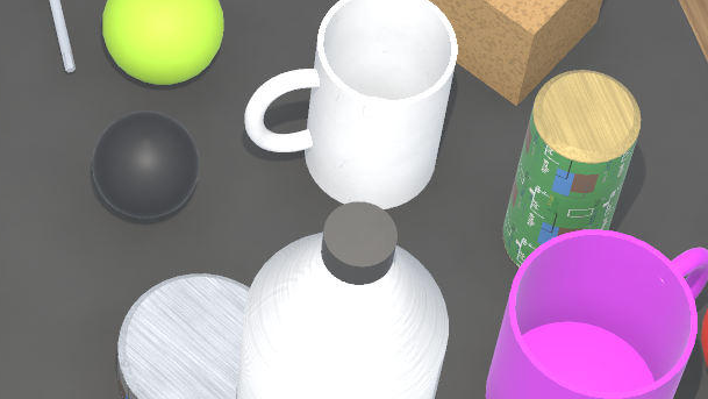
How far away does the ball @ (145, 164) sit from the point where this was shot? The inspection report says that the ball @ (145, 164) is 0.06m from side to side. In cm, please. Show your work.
Real size = 6.0 cm (your figure)
Opposite edges: (98, 188), (193, 140)
Apparent size = sqrt((193 - 98)^2 + (188 - 140)^2) = 106 px
Focal length: about 2780 px
Distance = focal length * real size / apparent size = 2780 * 6.0 / 106 = 157.4 cm
